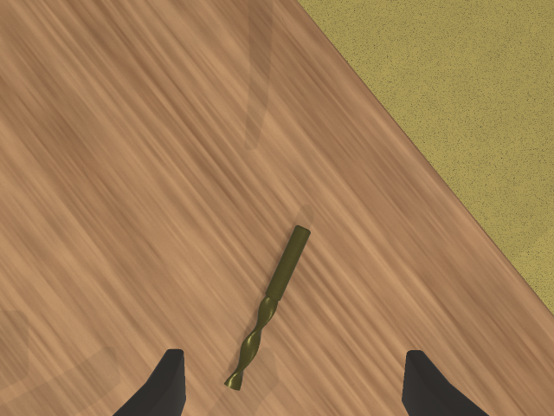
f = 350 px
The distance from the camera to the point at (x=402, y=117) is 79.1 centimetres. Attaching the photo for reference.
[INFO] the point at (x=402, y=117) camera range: 79.1 centimetres
